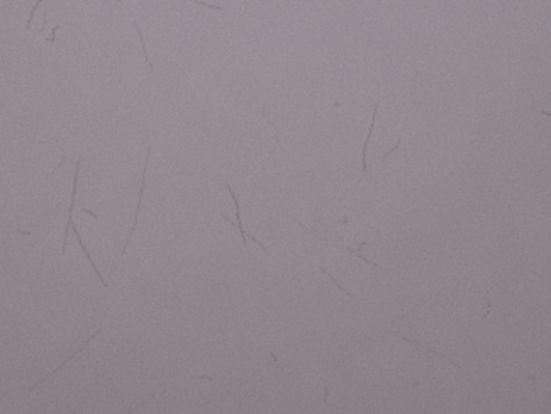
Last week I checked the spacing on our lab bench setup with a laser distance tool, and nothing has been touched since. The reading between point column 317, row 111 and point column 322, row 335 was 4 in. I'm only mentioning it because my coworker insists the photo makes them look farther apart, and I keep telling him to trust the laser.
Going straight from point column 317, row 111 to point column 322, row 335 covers 4 in.
